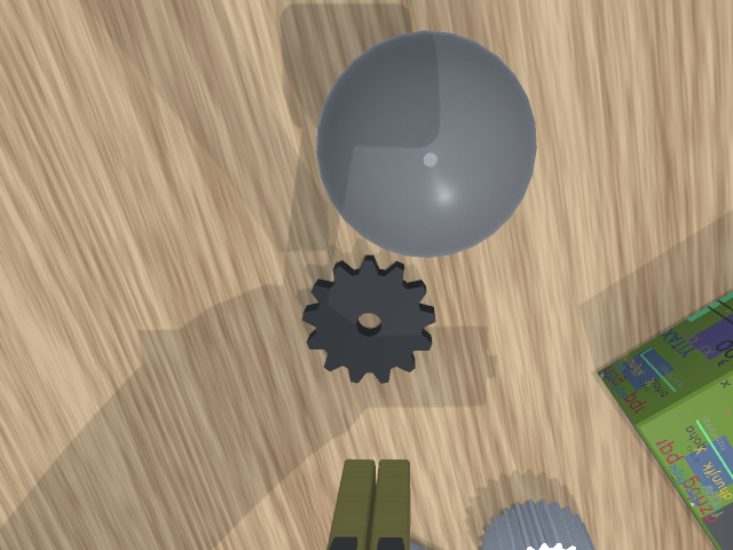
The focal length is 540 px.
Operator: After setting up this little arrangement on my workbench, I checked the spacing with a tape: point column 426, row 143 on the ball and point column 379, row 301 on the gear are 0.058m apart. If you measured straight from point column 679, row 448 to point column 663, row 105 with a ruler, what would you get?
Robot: 0.081m
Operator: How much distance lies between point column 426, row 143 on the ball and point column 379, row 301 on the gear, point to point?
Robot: 0.058m
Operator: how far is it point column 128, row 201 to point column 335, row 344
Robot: 0.064m
